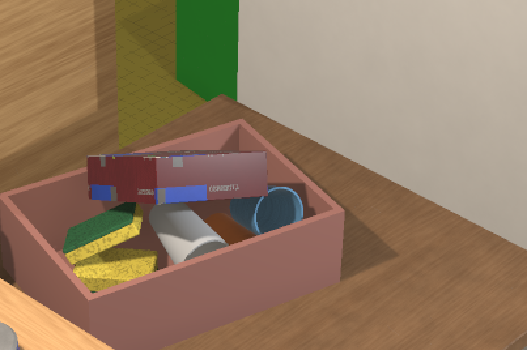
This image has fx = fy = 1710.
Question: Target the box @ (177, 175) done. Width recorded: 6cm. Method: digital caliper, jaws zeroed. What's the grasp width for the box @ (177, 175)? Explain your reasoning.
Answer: Actual size = 6.0 cm (given)
No estimate is needed, so the answer is 6.0 cm.
